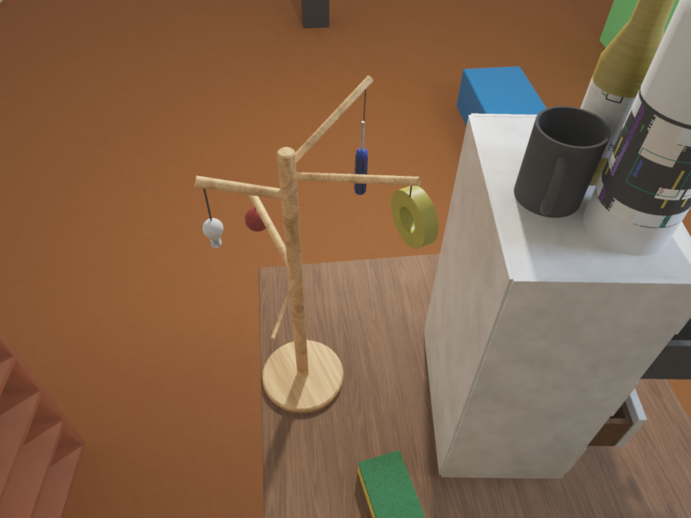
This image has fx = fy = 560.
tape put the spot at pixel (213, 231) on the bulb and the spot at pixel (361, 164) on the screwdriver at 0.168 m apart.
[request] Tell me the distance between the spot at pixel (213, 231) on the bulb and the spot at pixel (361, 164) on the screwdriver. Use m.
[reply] 0.168 m
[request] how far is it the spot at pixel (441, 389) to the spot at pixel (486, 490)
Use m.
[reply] 0.134 m
